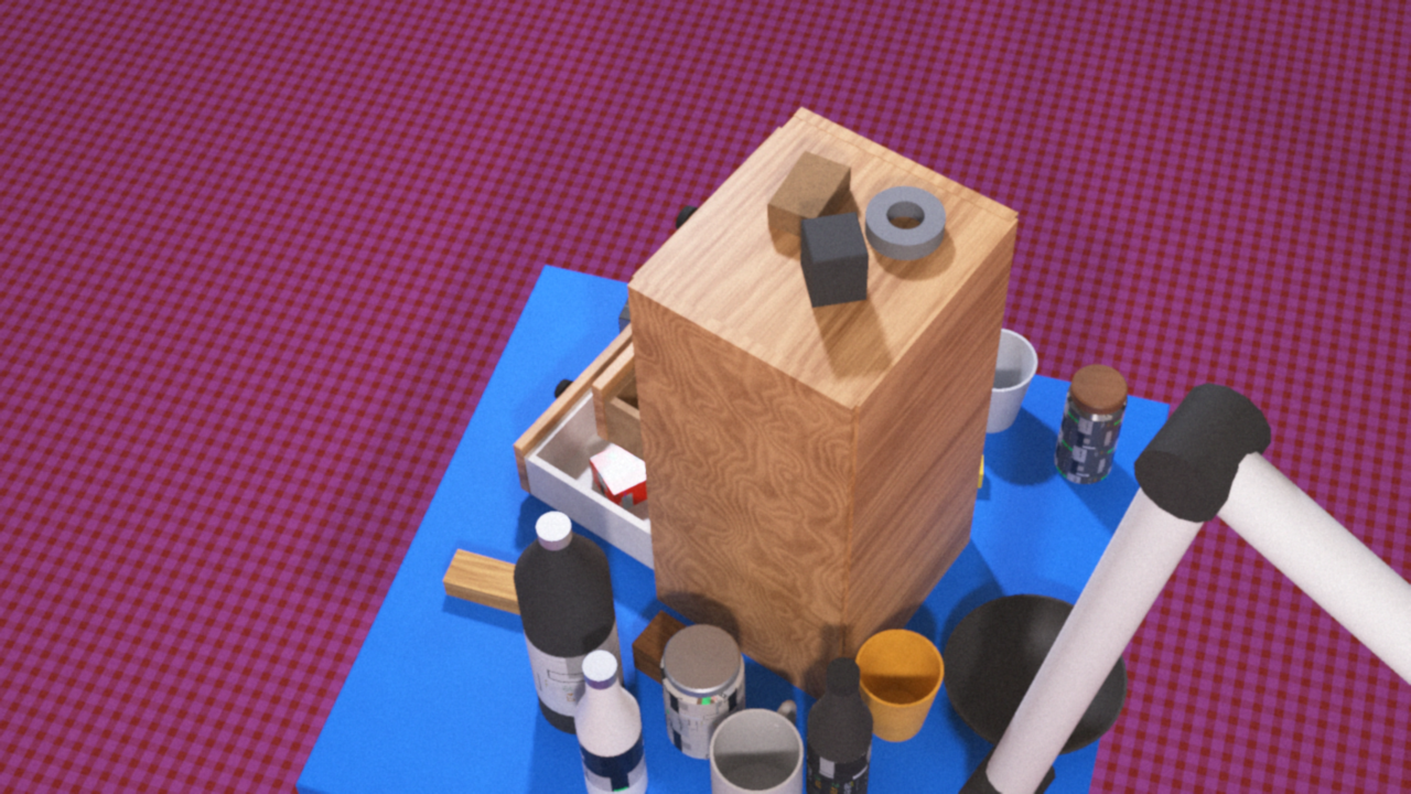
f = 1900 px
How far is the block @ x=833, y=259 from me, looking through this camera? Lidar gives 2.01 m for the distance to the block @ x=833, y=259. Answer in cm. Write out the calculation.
Distance from the camera ≈ 201.0 cm (given)
Answer: 201.0 cm
